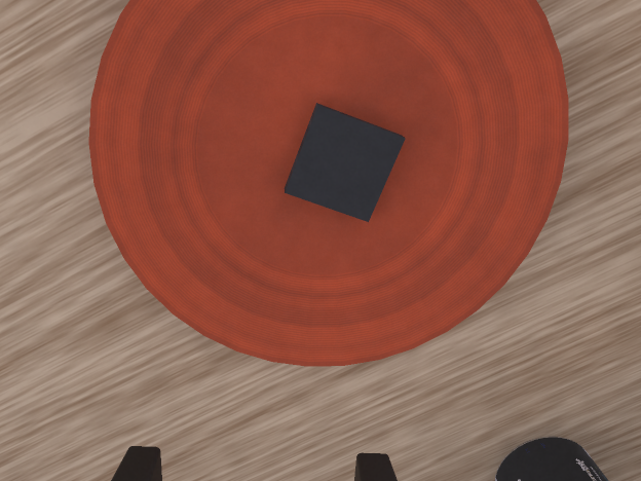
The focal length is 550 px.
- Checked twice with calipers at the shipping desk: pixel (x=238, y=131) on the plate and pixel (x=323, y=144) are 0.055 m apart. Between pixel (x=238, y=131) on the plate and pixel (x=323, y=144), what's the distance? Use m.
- You said it's 0.055 m.
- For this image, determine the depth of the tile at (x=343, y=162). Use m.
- It's 0.35 m away.
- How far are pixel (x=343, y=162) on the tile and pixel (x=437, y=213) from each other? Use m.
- 0.078 m
